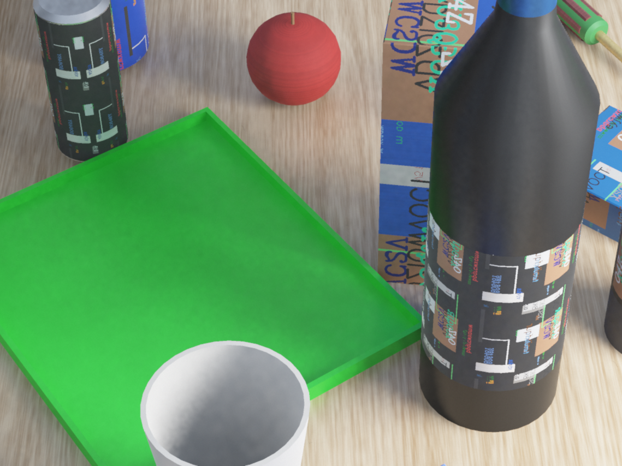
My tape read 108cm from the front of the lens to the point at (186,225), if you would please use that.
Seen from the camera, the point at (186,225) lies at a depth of 108cm.
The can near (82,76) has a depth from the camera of 107cm.
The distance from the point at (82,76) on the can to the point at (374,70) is 25cm.
